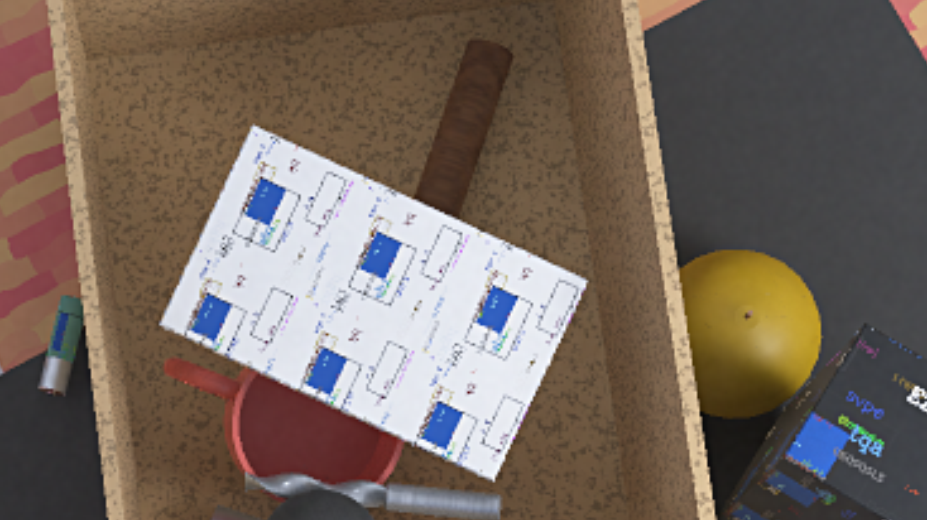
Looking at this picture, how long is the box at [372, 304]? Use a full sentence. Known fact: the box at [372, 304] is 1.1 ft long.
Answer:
The span of the box at [372, 304] along its longest direction is 1.1 ft.
